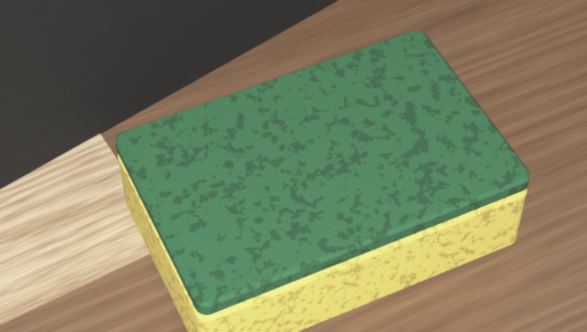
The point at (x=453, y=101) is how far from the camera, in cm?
38 centimeters
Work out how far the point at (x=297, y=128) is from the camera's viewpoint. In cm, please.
37 centimeters
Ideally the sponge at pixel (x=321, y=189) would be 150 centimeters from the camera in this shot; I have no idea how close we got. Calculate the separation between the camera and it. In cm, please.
36 centimeters
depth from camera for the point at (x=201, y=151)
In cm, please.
37 centimeters
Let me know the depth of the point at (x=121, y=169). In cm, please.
38 centimeters
